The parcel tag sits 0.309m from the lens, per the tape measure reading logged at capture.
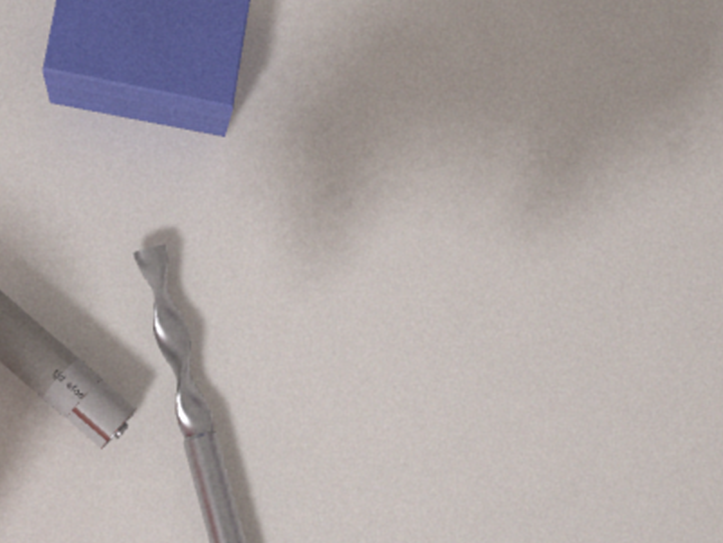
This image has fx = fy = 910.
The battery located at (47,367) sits 0.23m from the camera.
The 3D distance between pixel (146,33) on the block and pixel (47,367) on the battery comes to 0.093m.
